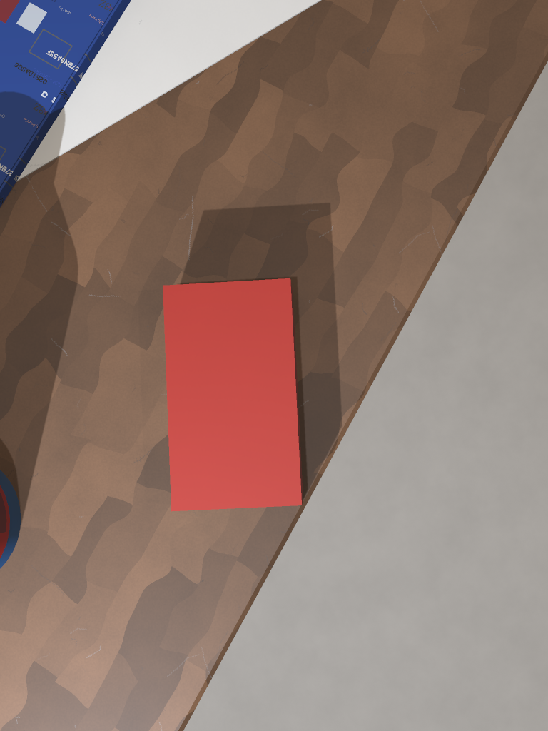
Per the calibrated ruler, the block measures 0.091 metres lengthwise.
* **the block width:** 0.052 metres
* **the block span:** 0.091 metres
